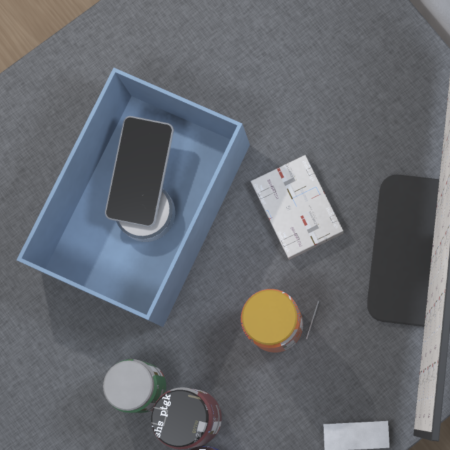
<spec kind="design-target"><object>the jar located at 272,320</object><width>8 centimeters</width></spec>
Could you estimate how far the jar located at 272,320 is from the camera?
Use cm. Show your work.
Actual size ≈ 9.1 cm
Edge pixels: (247, 300), (297, 340)
Size in the image = √((297 − 247)² + (340 − 300)²) = 64 px
Focal length ≈ 1090 px
Distance = focal length × actual size / size in the image = 1090 × 9.1 / 64 = 155.0 cm
